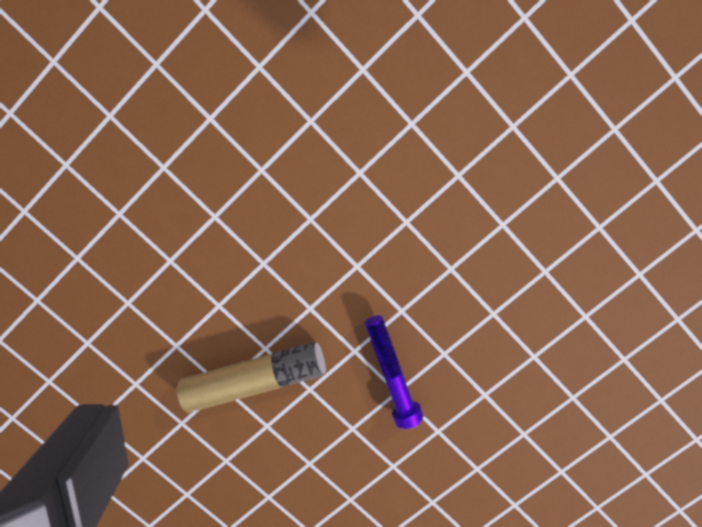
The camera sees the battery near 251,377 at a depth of 17.9 cm.
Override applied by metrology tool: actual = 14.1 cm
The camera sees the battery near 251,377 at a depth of 14.1 cm.
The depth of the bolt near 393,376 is 14.3 cm.
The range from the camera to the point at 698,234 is 13.7 cm.
